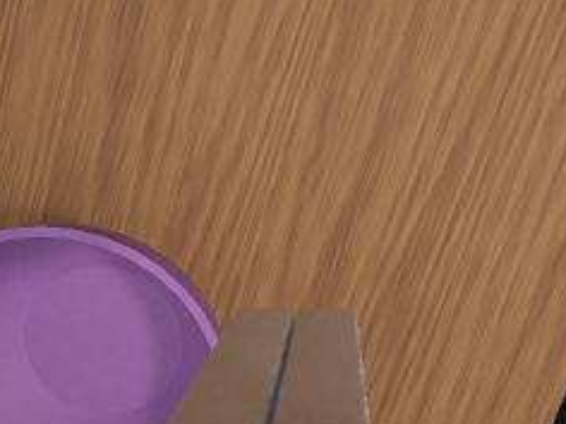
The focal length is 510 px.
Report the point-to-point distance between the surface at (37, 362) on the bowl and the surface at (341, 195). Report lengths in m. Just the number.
0.127
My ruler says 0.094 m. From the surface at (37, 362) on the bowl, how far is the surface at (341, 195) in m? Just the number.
0.094
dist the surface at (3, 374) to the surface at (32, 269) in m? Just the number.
0.031
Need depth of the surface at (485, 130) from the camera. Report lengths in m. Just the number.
0.125
